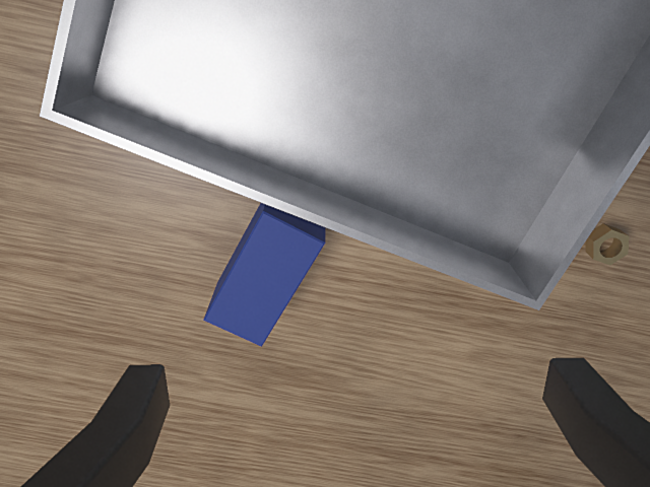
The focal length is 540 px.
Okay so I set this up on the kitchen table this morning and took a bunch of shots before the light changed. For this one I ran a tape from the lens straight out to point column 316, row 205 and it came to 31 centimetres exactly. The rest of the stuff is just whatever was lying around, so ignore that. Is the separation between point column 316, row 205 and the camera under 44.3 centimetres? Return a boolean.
true
